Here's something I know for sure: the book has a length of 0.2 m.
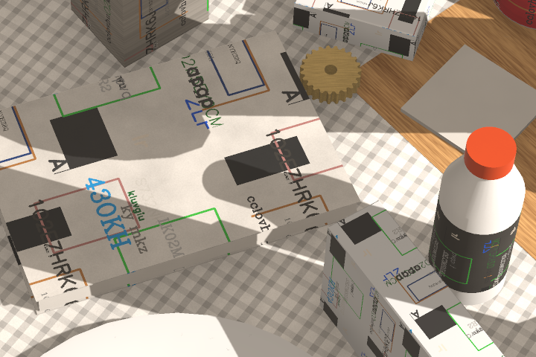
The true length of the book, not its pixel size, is 0.2 m.
